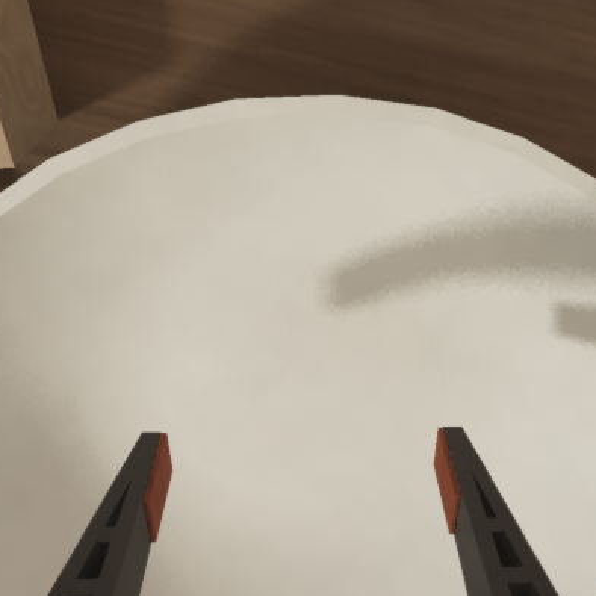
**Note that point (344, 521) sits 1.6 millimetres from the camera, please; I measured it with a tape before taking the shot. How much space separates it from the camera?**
About 213 millimetres, going by the photo. Is 1.6 millimetres a typo?

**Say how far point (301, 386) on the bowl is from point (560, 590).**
About 96 millimetres.

